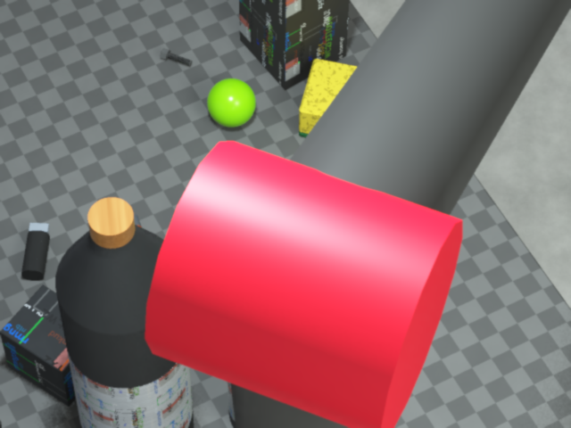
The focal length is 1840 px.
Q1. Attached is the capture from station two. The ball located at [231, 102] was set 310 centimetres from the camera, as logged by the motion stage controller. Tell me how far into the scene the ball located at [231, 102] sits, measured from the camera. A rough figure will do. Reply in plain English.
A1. The depth is 310 centimetres.

